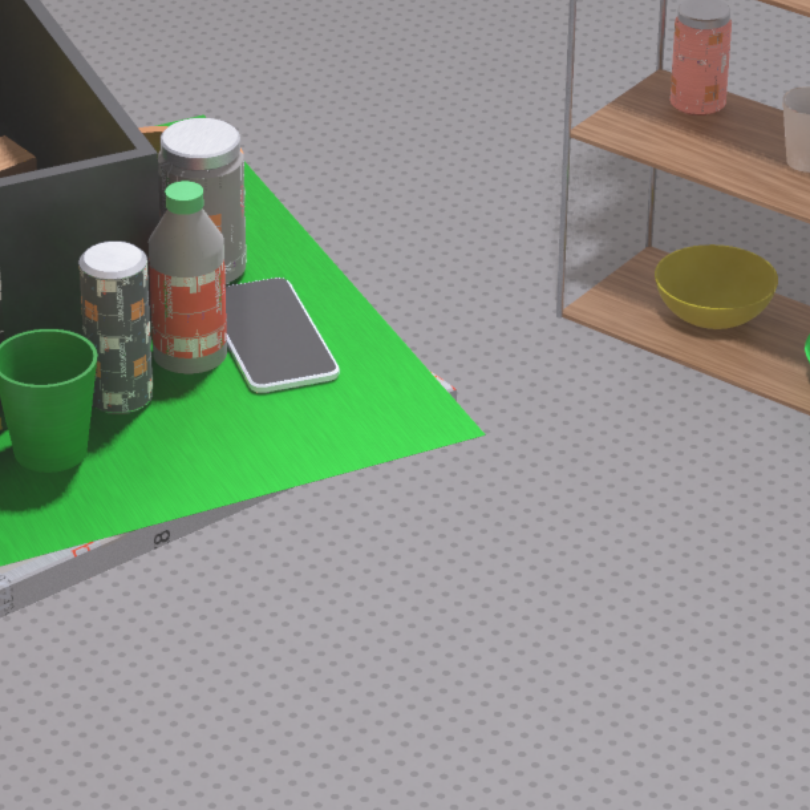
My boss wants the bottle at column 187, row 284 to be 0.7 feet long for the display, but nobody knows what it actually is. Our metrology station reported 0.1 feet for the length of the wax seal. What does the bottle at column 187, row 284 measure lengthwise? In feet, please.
Around 0.5 feet, longest side.
